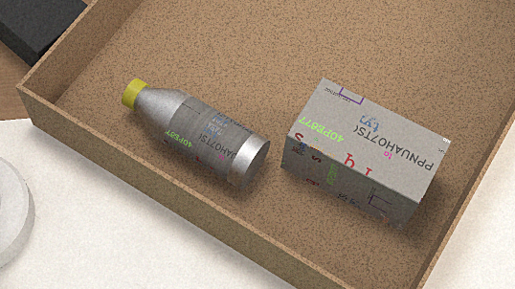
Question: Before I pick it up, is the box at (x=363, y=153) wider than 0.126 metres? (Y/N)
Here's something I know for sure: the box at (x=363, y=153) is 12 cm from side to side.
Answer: N.

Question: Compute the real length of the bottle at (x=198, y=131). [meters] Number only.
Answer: 0.139

